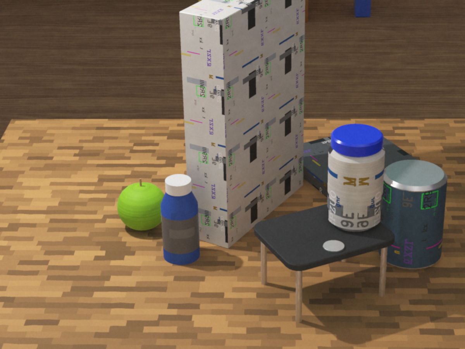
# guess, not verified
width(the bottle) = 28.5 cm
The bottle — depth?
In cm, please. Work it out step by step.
Physical span ~ 4.3 cm
Opposite edges: (161, 220), (198, 218)
Span in pixels = sqrt((198 - 161)**2 + (220 - 218)**2) = 37 px
Focal length ~ 1080 px
Distance from the camera = focal length * physical span / span in pixels = 1080 * 4.3 / 37 = 125.5 cm
